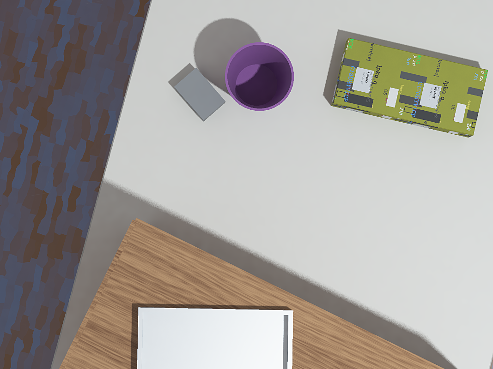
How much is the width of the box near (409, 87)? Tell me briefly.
The width of the box near (409, 87) is 0.09 m.
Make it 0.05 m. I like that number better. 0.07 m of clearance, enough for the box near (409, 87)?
no
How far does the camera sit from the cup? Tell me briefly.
The z-distance from the camera to the cup is 2.04 m.
